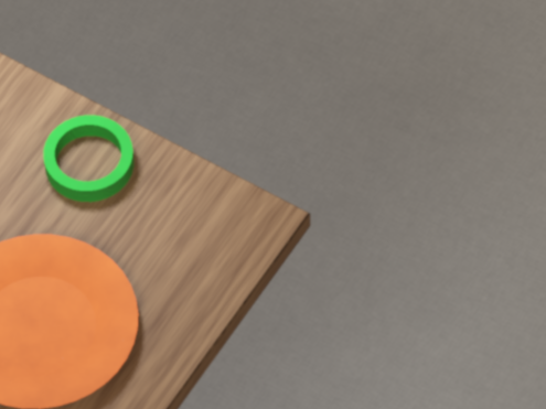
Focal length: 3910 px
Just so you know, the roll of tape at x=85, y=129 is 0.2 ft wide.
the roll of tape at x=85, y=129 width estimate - 0.2 ft
